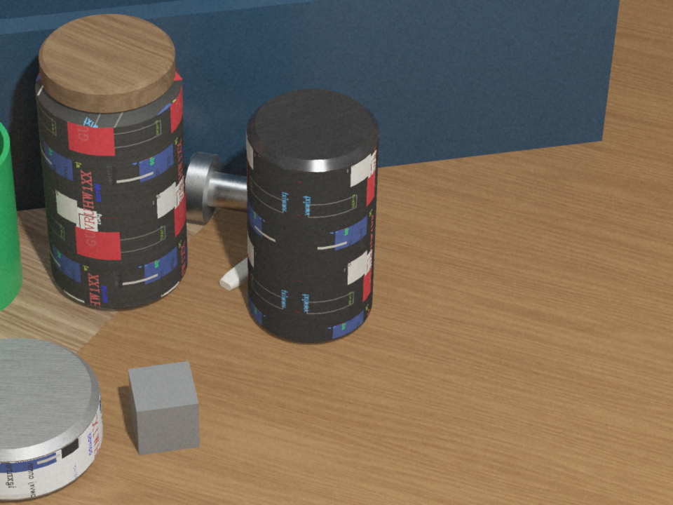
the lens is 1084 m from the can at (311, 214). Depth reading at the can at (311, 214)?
Roughly 1084 millimetres. The 1084 m figure must have the wrong number or unit.
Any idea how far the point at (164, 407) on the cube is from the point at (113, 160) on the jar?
126 millimetres.
